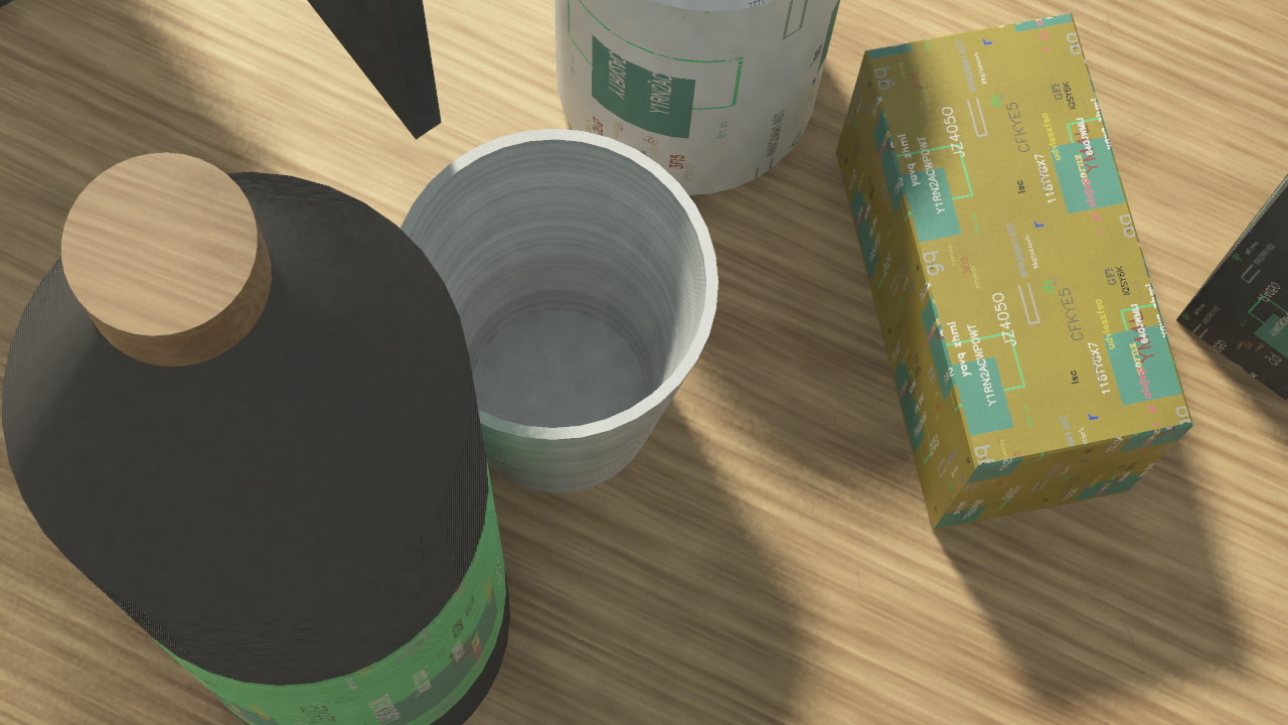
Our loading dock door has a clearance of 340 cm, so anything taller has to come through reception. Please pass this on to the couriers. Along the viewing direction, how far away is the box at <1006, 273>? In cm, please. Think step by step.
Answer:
True span ≈ 14.0 cm
Opposite edges: (950, 35), (1069, 502)
Apparent span = √((1069 - 950)² + (502 - 35)²) = 482 px
Focal length ≈ 2160 px
Distance = focal length × true span / apparent span = 2160 × 14.0 / 482 = 62.7 cm
